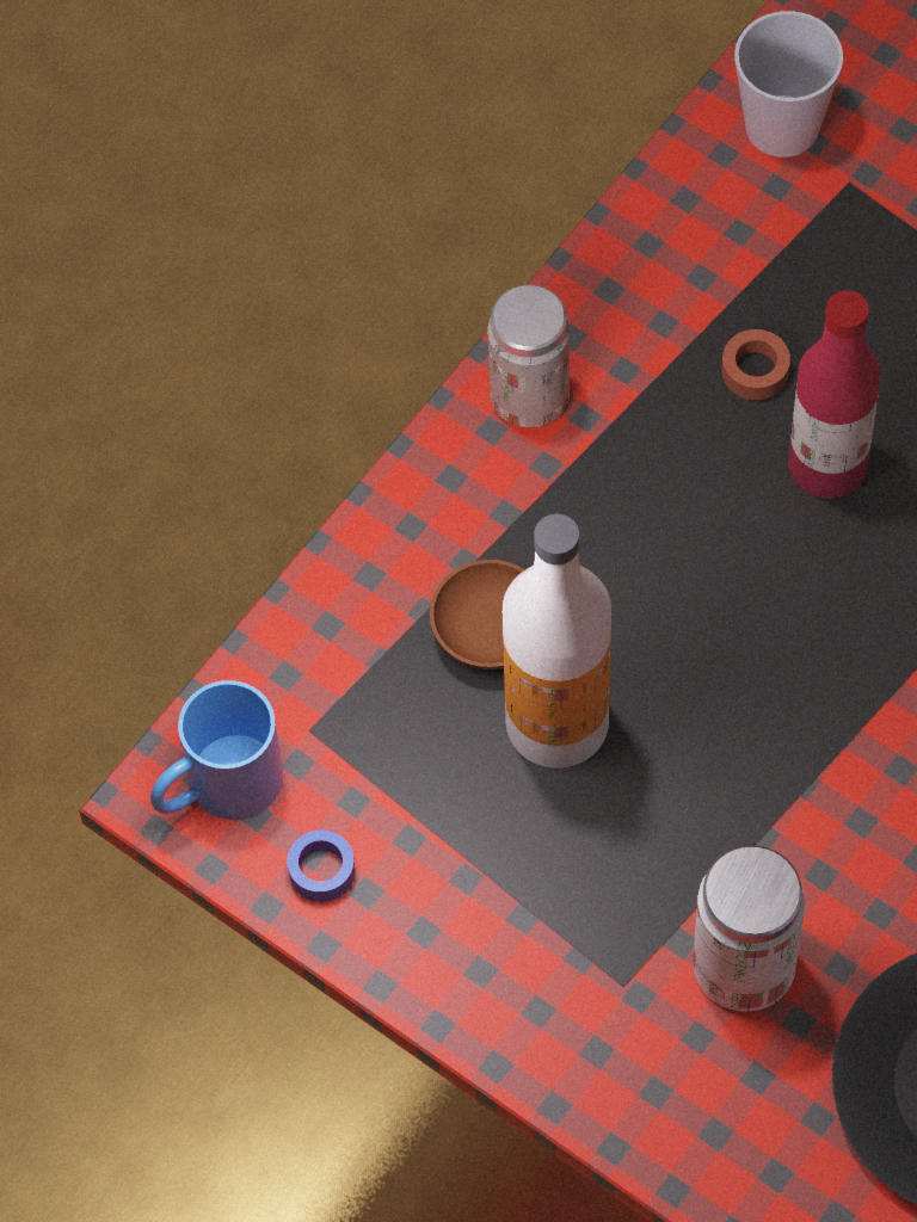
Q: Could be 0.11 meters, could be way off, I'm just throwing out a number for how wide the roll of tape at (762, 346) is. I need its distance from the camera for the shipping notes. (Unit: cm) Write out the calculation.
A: True size ~ 5.0 cm
Opposite edges: (722, 364), (788, 364)
Size in pixels = 788 - 722 = 66 px
Focal length ~ 3950 px
Distance = focal length * true size / size in pixels = 3950 * 5.0 / 66 = 299.2 cm
